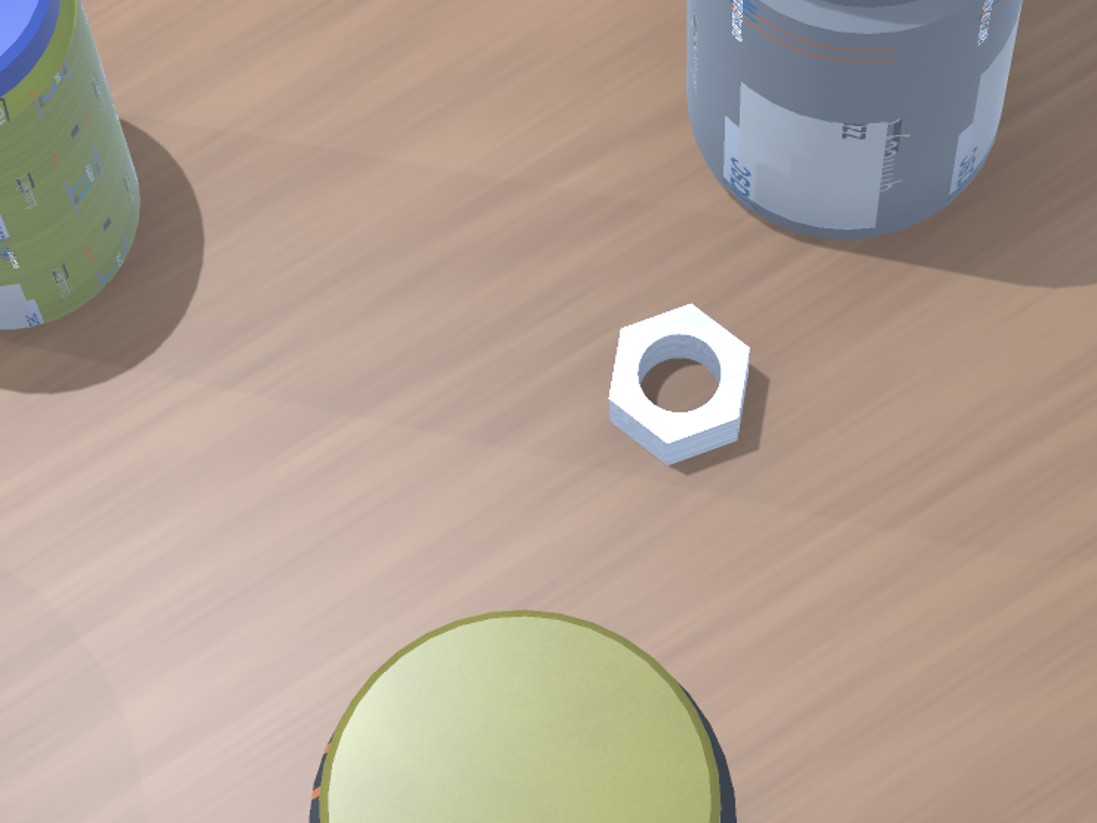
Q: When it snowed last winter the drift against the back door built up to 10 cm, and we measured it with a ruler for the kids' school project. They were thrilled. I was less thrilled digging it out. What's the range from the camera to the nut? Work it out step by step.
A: Actual size ≈ 3.2 cm
Opposite edges: (614, 373), (743, 395)
Size in the image = √((743 - 614)² + (395 - 373)²) = 131 px
Focal length ≈ 4160 px
Depth = focal length × actual size / size in the image = 4160 × 3.2 / 131 = 101.6 cm
